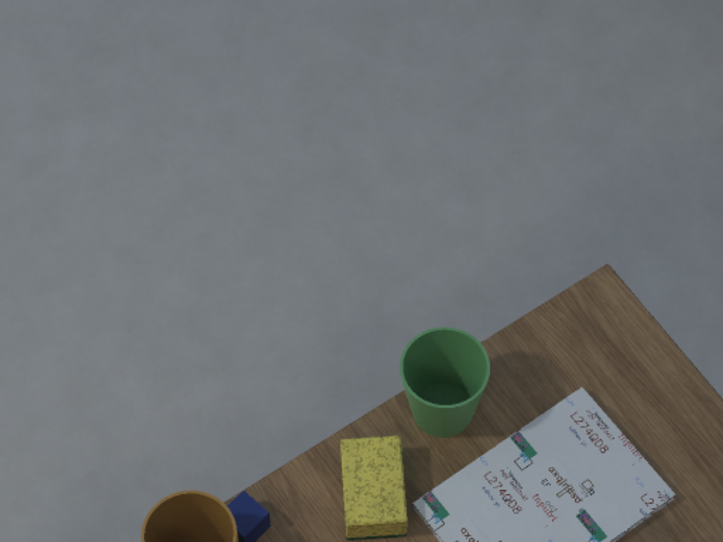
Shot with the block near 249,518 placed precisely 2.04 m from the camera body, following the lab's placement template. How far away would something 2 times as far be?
That would be 4.08 m.

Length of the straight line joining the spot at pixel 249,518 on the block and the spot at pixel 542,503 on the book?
Straight line: 0.28 m.

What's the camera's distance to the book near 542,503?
2.07 m.

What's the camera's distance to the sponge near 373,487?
Depth: 2.05 m.

